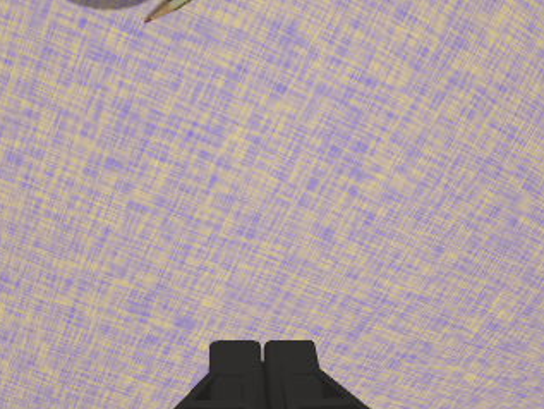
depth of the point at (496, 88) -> Approx. 39.6 cm
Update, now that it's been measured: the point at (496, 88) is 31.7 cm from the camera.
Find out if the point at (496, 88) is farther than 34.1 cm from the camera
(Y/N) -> N
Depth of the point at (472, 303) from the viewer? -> Approx. 37.3 cm
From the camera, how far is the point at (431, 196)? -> Approx. 33.8 cm
